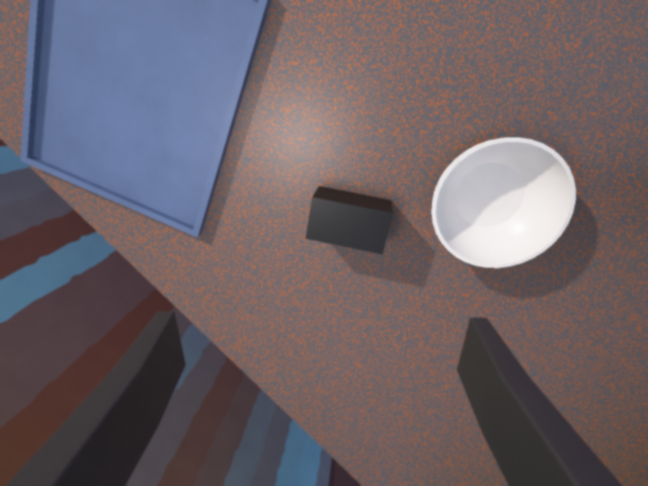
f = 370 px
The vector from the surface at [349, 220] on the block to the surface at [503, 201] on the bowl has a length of 6 in.
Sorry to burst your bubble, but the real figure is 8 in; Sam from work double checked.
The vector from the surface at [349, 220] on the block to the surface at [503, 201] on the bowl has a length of 8 in.
